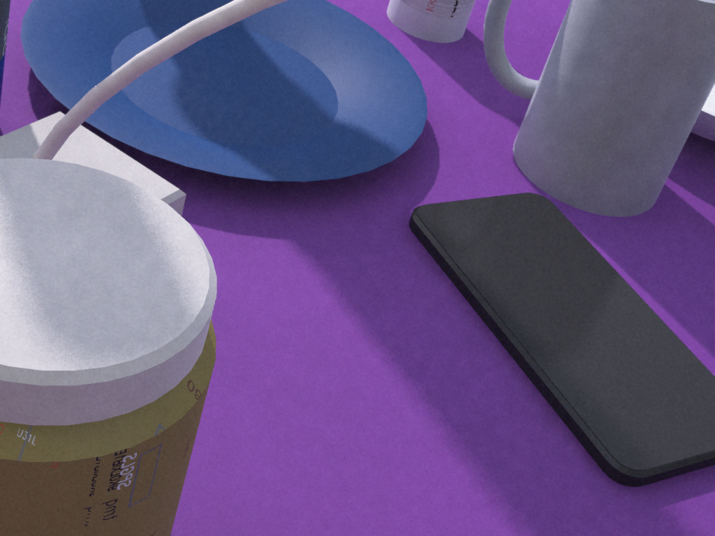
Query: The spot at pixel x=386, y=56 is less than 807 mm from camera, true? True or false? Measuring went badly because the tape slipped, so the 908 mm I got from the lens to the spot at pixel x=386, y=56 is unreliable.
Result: True.
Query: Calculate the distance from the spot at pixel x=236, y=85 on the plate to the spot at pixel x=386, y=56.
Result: 83 mm.
